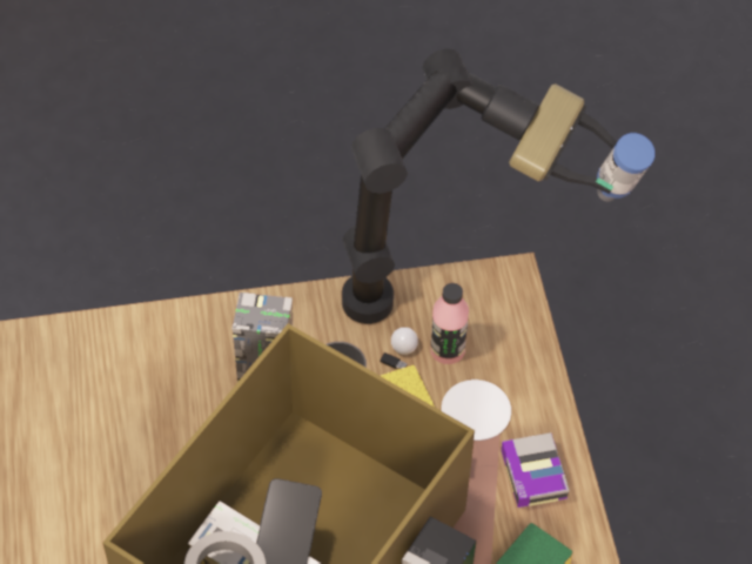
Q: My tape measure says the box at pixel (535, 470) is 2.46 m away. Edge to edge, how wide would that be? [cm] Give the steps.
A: Depth ≈ 246.0 cm (your figure)
Endpoints: (508, 477), (559, 462)
Size in pixels = √((559 − 508)² + (477 − 462)²) = 53 px
Focal length ≈ 1740 px
Actual size = depth × size in pixels ÷ focal length = 246.0 × 53 ÷ 1740 = 7.5 cm
